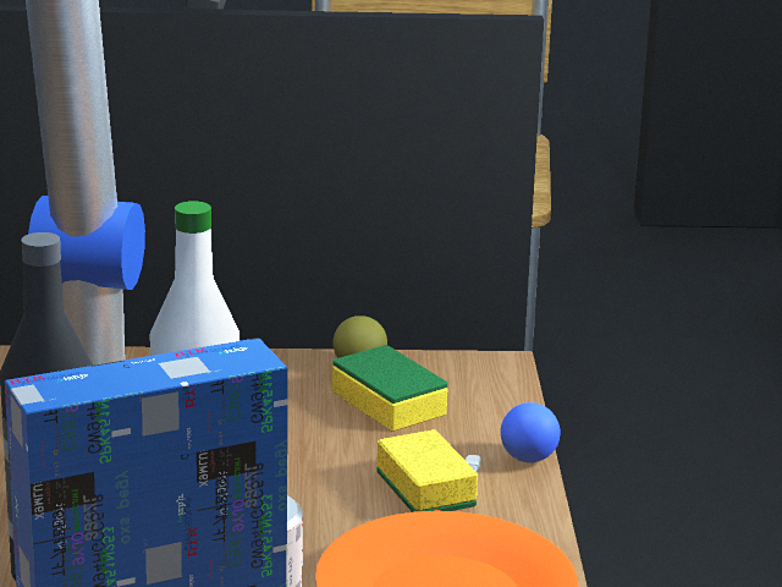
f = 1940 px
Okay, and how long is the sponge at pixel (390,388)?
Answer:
0.12 metres
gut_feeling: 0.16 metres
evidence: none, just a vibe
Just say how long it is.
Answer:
0.12 metres
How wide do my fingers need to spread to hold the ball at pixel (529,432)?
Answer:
0.05 metres
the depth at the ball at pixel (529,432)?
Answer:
1.81 metres
